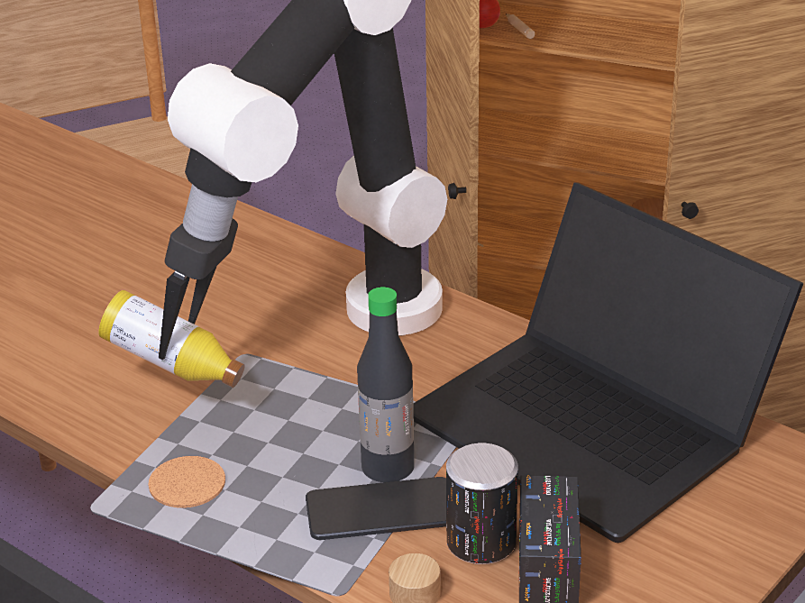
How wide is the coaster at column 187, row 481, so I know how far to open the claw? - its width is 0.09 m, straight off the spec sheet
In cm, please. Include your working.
Actual size = 9.0 cm (from the question)
There's nothing to calculate: the width is 9.0 cm.
